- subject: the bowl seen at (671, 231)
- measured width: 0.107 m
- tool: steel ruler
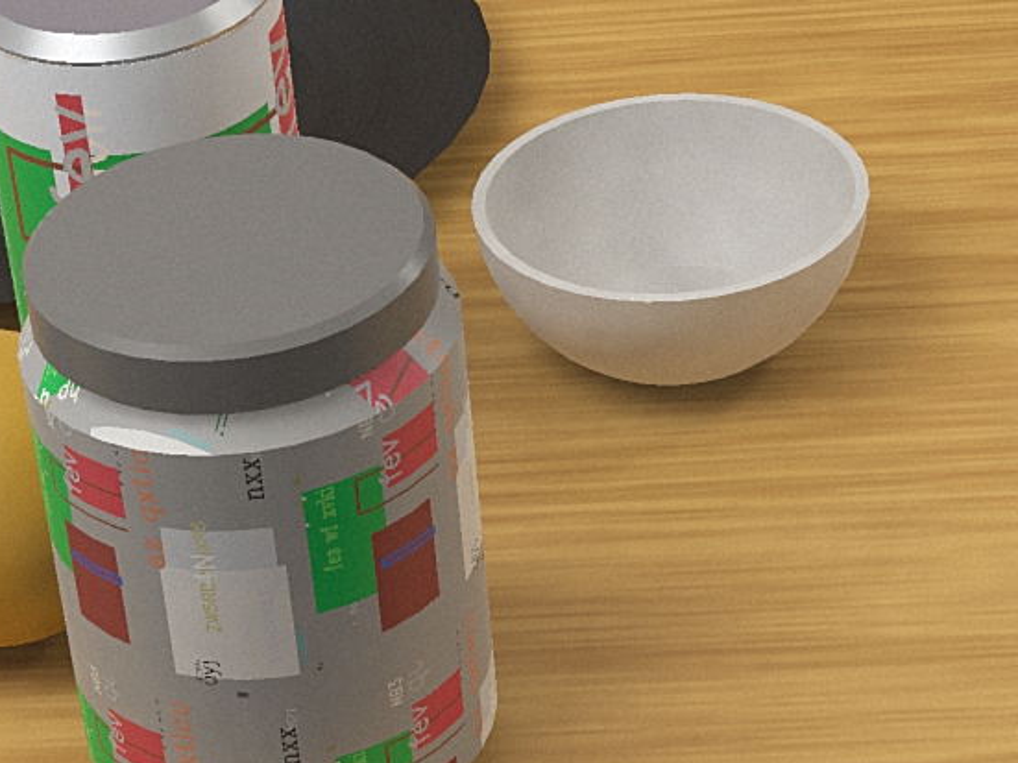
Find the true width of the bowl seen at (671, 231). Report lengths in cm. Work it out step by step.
Real size ≈ 10.7 cm (as stated)
There's nothing to calculate: the width is 10.7 cm.
